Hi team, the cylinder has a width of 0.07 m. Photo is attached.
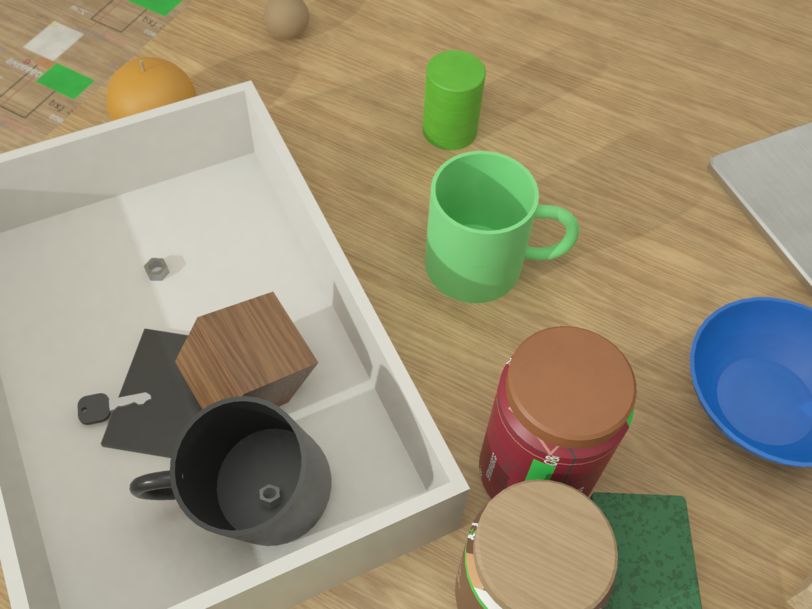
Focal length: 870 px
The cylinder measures 0.07 m across.
